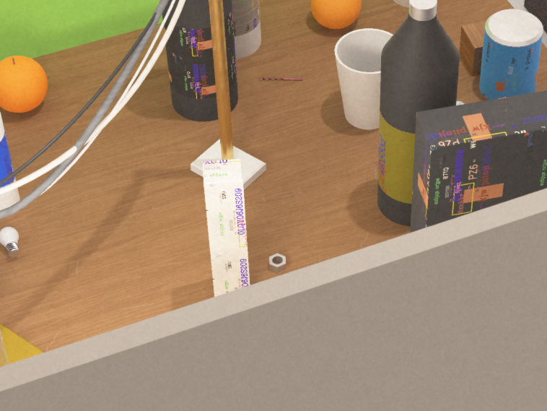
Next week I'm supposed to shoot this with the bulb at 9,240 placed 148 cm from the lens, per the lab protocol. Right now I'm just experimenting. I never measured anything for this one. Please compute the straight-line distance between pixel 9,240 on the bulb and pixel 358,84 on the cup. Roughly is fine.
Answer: 47 cm
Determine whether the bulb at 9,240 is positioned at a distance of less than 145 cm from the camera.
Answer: No
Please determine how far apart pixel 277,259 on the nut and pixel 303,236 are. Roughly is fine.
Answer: 5 cm
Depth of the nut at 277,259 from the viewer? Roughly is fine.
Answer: 176 cm
